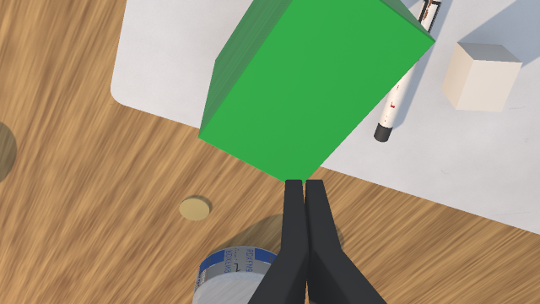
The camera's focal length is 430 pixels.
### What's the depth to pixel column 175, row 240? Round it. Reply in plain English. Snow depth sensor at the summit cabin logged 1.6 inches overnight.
Approximately 14 inches.

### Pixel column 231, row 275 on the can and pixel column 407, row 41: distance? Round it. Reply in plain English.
~9 inches

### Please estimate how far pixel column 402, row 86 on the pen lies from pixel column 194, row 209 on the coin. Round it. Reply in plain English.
approx 7 inches

